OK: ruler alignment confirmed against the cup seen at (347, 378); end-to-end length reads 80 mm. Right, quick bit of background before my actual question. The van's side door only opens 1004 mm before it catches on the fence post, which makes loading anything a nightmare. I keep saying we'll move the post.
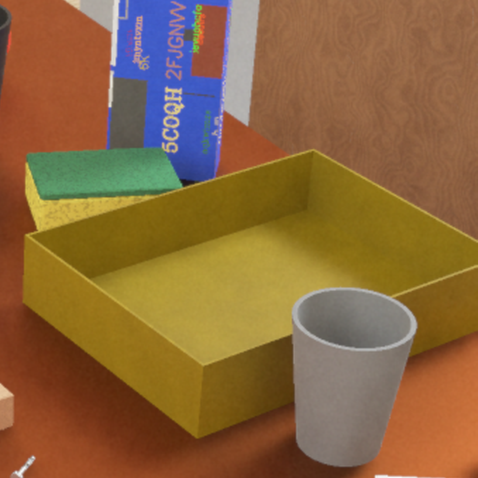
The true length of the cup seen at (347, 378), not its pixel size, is 80 mm.
